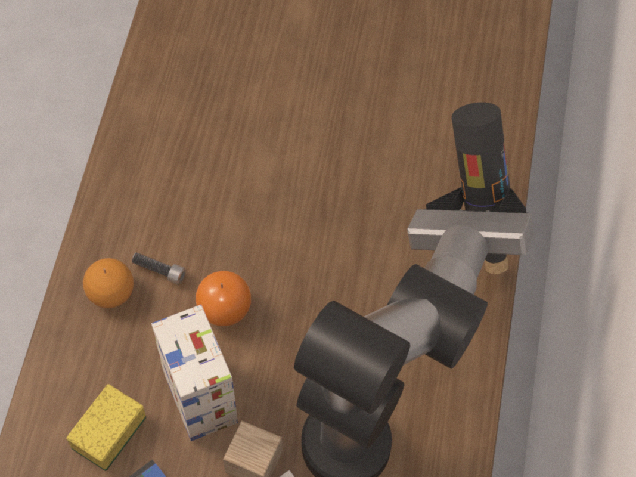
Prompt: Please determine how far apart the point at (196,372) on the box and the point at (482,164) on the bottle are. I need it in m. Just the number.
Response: 0.43

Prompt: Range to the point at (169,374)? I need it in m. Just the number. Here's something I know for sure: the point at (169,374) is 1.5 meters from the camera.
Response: 1.5

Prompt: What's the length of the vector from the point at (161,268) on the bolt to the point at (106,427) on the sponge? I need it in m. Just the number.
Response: 0.23

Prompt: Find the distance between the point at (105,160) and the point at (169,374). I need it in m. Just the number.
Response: 0.39

